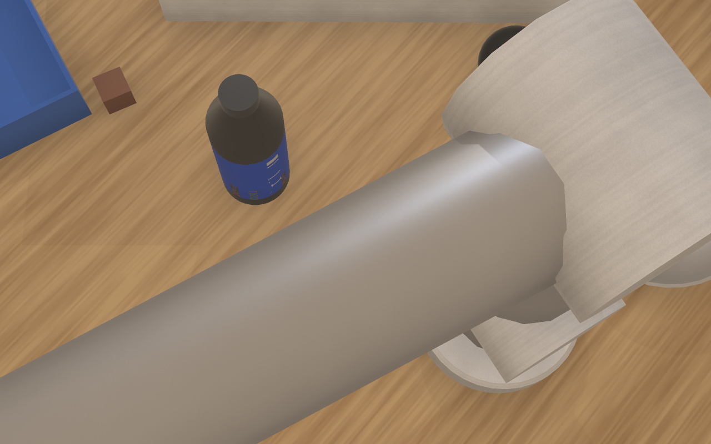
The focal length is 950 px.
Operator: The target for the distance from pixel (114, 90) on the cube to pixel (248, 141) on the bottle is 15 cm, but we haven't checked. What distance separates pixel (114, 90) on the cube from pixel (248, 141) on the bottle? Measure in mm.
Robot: Approximately 194 mm
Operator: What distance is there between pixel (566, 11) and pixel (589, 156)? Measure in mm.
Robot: Approximately 64 mm
